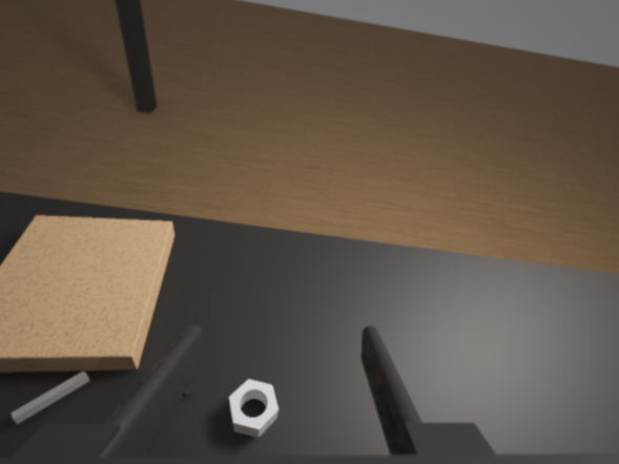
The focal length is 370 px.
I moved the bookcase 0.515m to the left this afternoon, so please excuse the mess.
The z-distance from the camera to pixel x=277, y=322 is 0.34m.
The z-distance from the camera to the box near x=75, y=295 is 0.31m.
